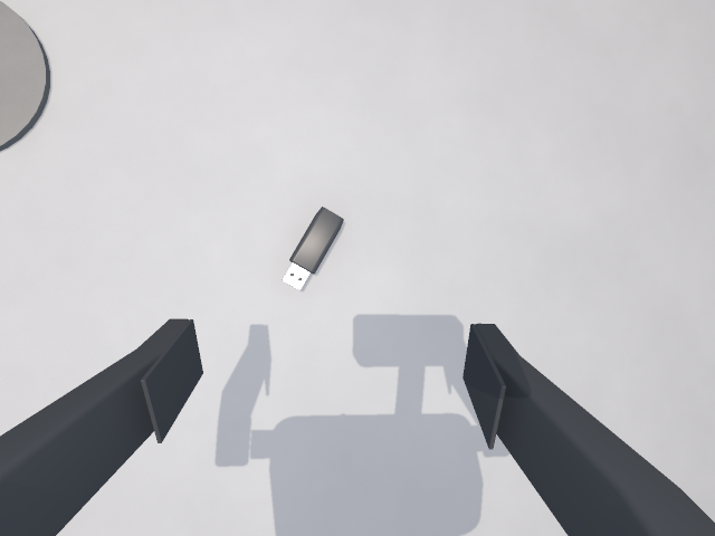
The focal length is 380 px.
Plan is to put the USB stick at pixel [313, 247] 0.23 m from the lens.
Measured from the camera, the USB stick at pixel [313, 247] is 0.213 m away.
